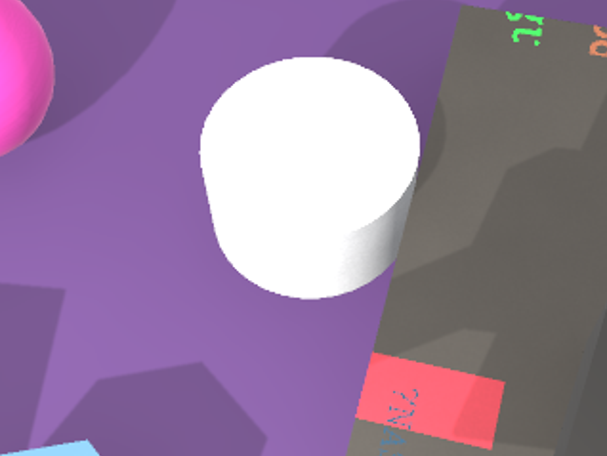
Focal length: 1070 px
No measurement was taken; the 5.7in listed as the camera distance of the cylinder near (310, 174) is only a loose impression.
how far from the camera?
The camera sees the cylinder near (310, 174) at a depth of 8.9in.
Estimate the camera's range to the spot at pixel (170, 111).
Relative to the camera, the spot at pixel (170, 111) sits at a depth of 10.6in.
